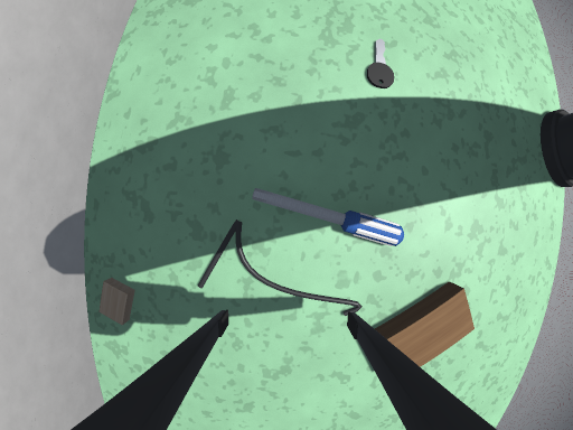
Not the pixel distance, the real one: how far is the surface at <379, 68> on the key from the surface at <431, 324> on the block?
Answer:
~20.5 cm
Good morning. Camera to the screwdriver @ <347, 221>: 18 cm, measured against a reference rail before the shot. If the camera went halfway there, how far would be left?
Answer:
9 cm
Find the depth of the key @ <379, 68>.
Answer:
~18.7 cm
